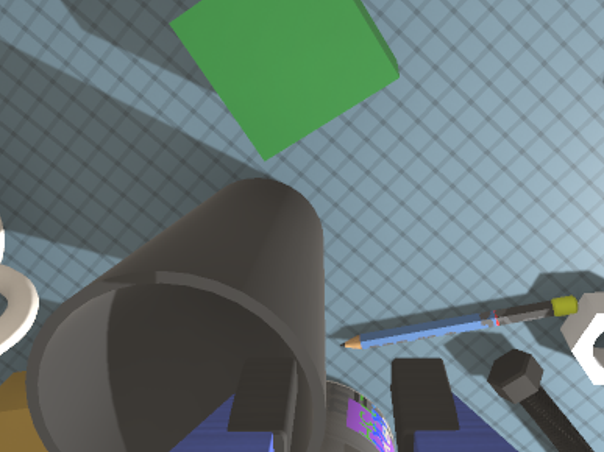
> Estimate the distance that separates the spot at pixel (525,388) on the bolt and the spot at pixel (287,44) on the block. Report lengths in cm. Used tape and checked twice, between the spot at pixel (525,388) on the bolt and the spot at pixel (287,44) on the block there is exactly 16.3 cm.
From what you told me, 16.3 cm.
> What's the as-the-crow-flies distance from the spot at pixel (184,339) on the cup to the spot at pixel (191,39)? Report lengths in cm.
I get 10.1 cm.
